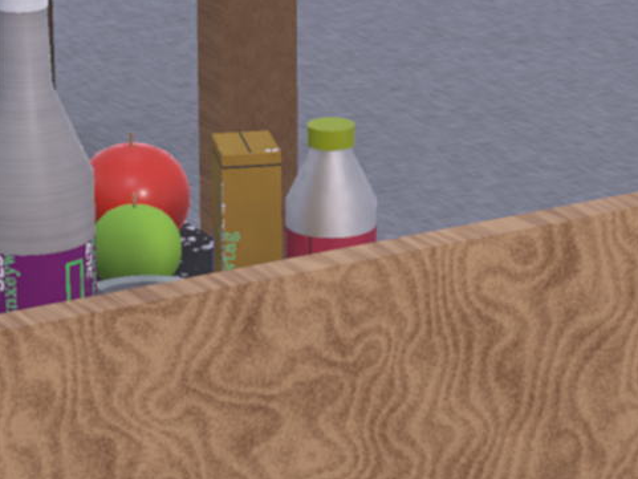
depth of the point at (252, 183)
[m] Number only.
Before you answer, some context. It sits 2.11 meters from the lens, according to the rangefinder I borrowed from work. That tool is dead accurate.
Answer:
2.11
